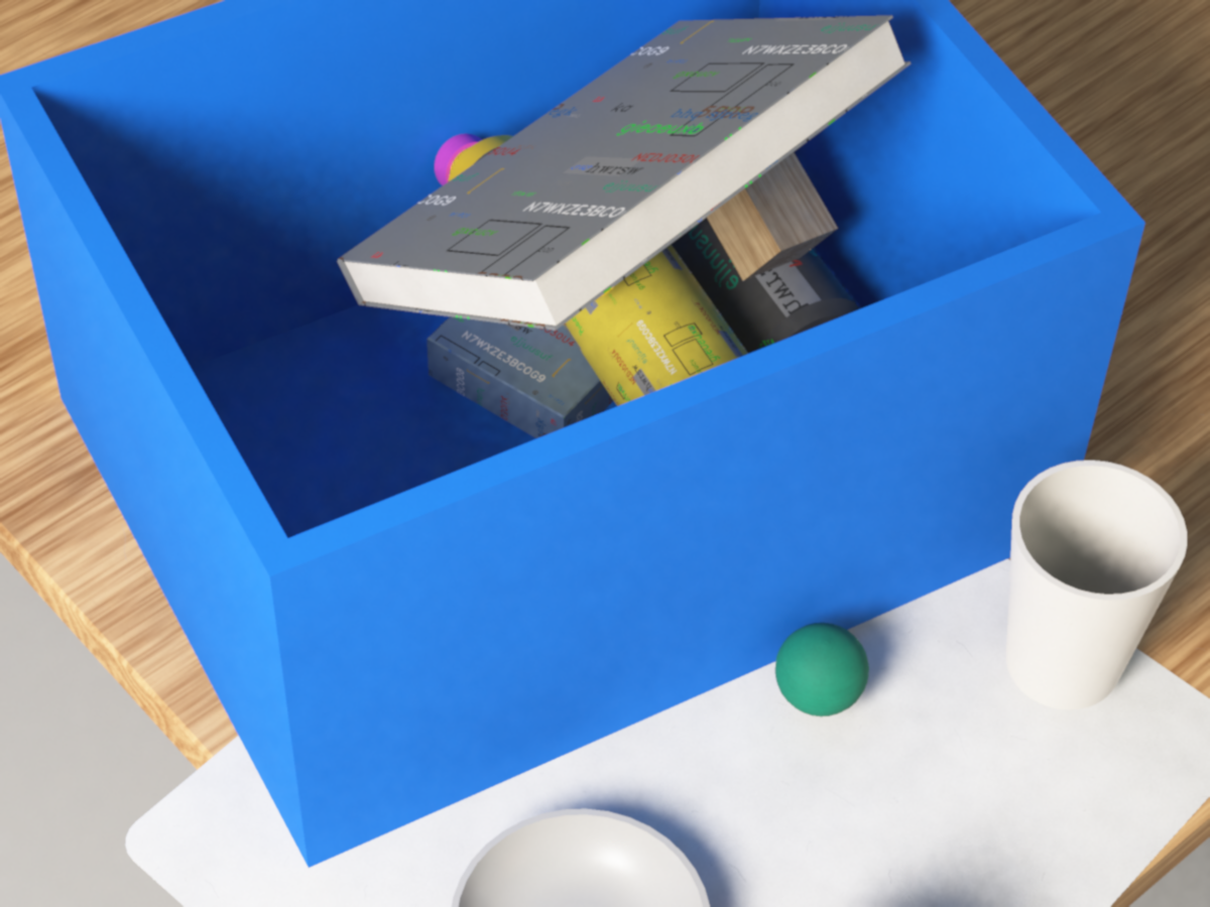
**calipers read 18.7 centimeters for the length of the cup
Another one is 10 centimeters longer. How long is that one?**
28.7 centimeters

